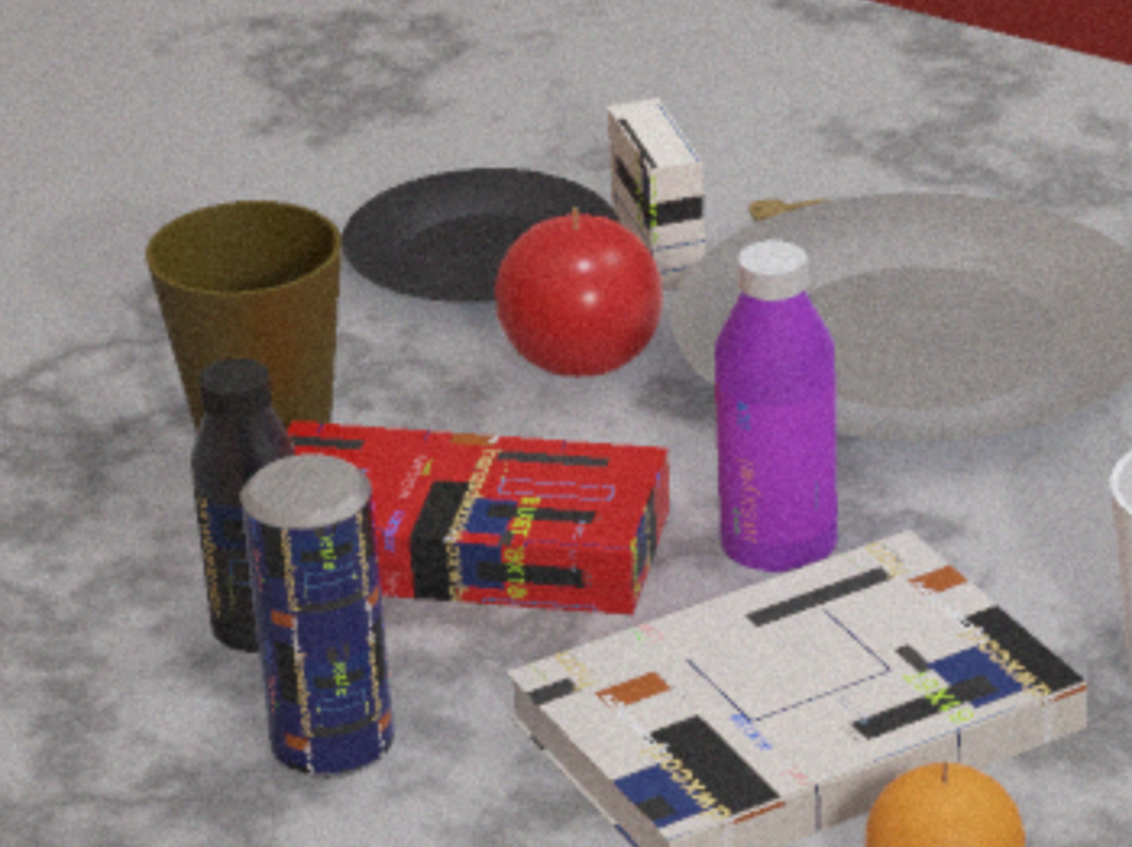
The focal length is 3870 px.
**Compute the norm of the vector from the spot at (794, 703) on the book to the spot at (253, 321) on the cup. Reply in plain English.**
roughly 0.34 metres

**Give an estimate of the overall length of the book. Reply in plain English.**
It's 0.21 metres long.

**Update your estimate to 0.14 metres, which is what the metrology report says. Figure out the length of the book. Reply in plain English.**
It's 0.14 metres long.

